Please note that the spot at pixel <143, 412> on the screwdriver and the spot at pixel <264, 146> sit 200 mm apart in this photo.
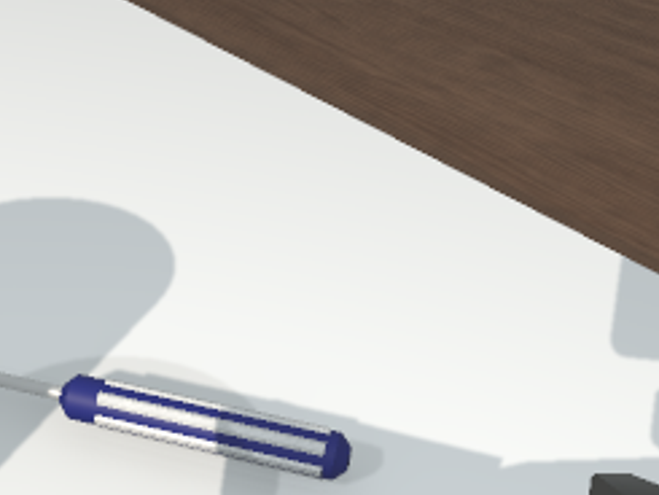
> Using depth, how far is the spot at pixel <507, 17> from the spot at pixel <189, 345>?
3065 mm
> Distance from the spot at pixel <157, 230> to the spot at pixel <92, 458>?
128 mm
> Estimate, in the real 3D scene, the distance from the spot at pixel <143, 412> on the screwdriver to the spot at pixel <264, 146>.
200 mm
